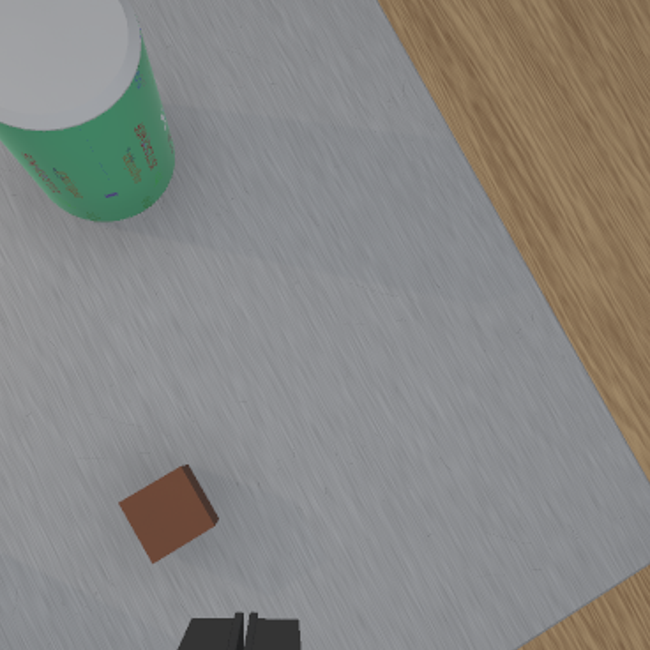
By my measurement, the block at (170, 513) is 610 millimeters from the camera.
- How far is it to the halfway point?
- Going by the figure you gave, it's 305 millimeters.
